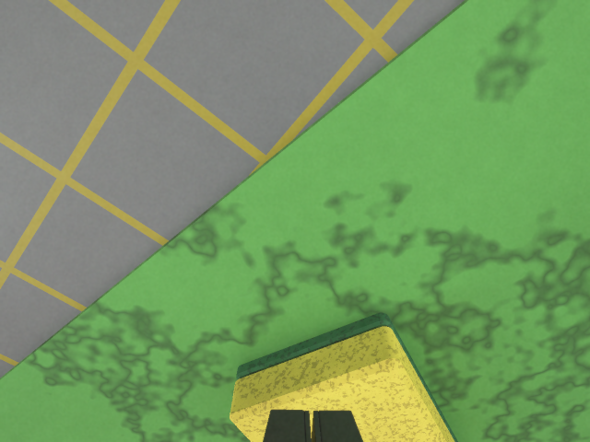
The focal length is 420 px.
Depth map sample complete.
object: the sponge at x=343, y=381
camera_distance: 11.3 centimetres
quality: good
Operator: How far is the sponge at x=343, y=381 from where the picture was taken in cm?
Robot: 11.3 centimetres.
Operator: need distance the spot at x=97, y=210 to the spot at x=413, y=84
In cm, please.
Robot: 8.7 centimetres.
